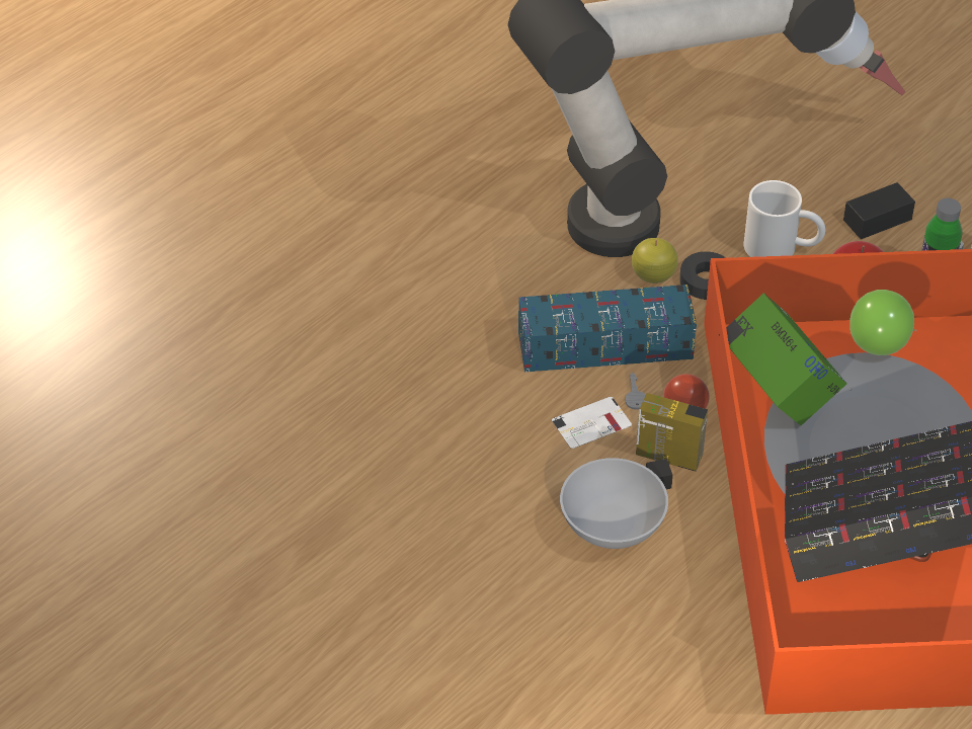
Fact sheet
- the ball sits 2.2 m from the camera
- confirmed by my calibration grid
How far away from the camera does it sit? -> Depth: 2.2 m.
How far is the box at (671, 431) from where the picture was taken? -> That's 2.2 m.
